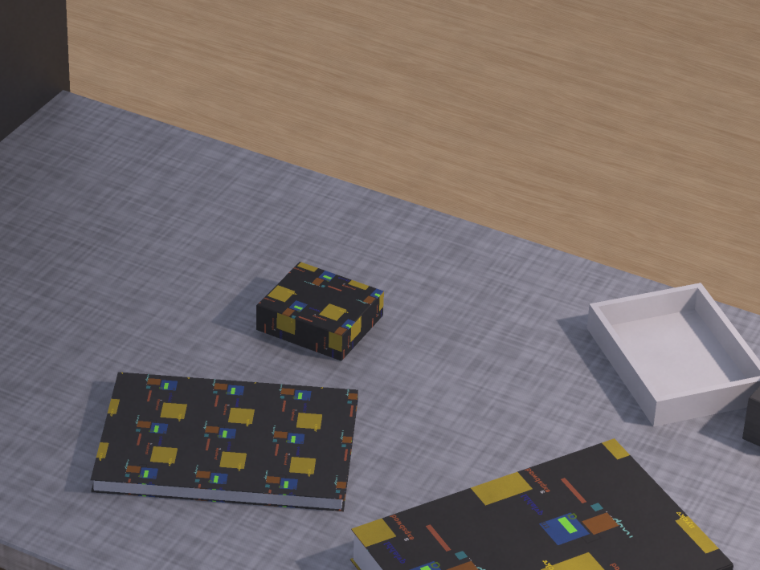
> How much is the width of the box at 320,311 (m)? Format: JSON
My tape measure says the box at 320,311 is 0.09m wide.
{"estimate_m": 0.09}
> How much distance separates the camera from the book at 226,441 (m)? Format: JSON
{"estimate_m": 1.95}
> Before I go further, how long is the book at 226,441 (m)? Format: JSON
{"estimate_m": 0.2}
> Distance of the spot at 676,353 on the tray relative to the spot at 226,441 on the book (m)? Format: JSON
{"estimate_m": 0.4}
